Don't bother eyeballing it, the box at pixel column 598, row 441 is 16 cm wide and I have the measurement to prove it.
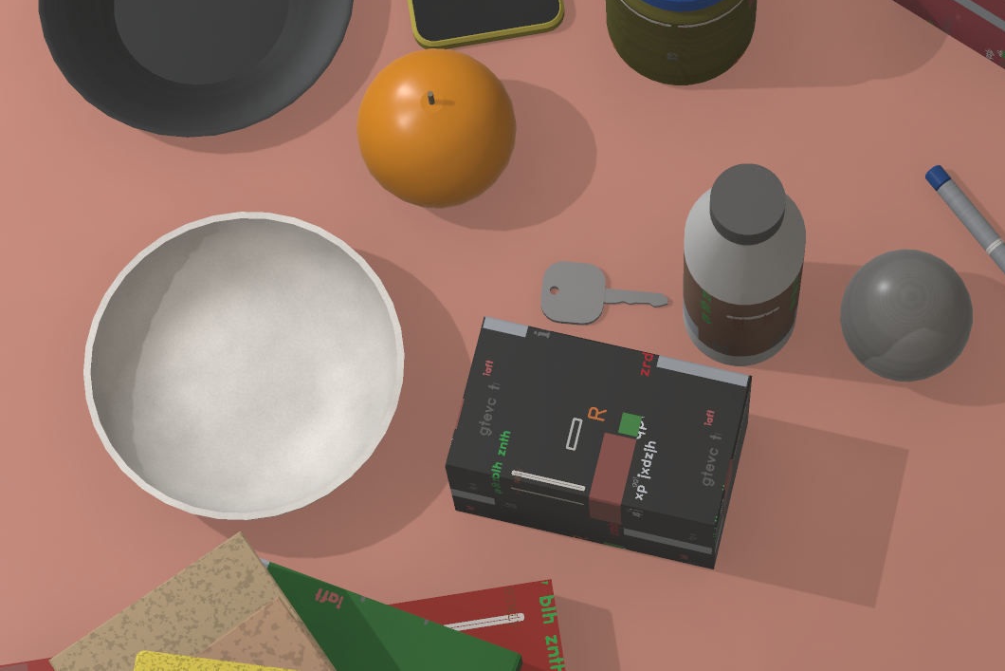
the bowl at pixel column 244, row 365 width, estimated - 19 cm
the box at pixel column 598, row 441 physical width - 16 cm
